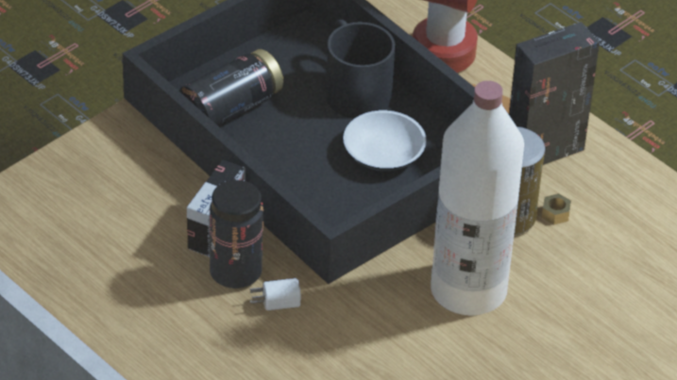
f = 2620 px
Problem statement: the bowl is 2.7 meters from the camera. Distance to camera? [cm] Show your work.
Depth = 270.0 cm (from the question)
No estimate is needed, so the answer is 270.0 cm.
